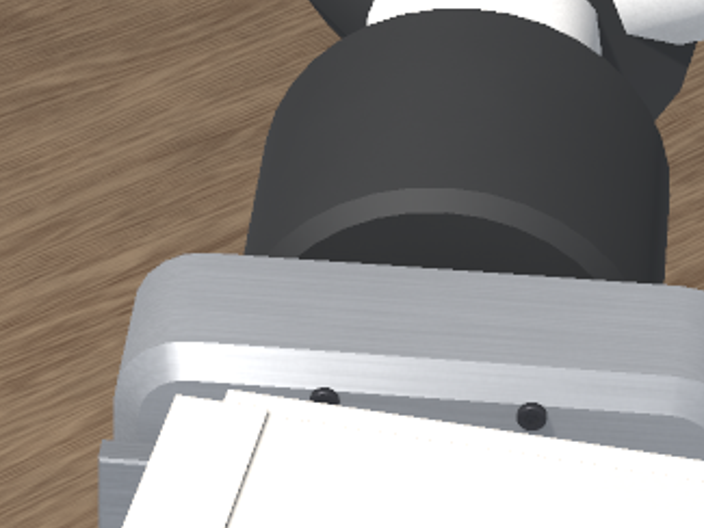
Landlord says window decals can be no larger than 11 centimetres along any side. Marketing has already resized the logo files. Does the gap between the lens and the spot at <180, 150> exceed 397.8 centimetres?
nope
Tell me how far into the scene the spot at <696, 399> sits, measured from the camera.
79.3 centimetres
